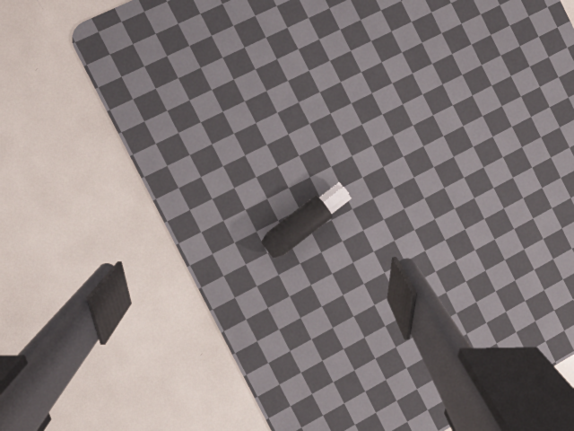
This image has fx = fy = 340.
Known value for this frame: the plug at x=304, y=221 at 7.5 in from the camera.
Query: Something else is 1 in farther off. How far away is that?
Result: 8.5 in.
